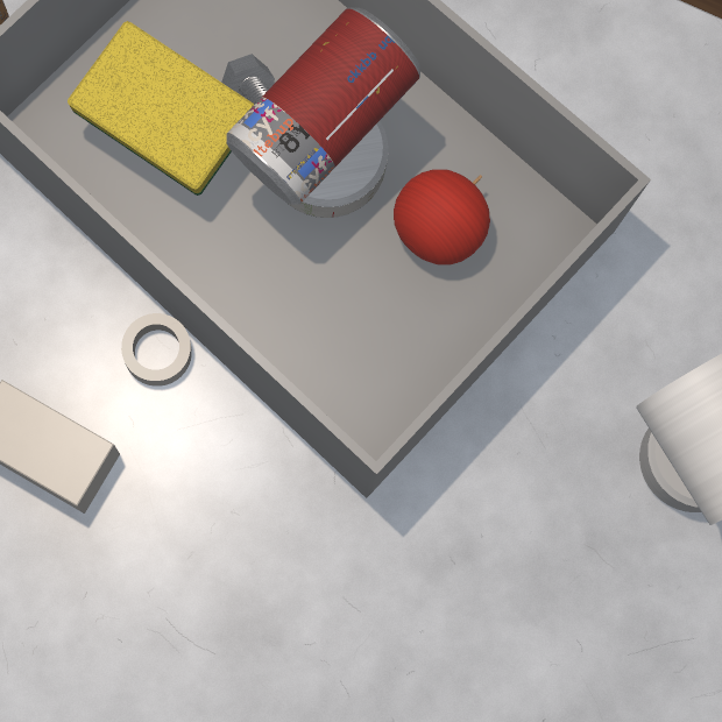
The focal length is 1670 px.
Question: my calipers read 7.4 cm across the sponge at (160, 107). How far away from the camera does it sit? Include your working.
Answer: Actual span = 7.4 cm (your figure)
Endpoints: (131, 152), (191, 63)
Apparent span = √((191 − 131)² + (152 − 63)²) = 107 px
Depth = focal length × actual span ÷ apparent span = 1670 × 7.4 ÷ 107 = 115.5 cm
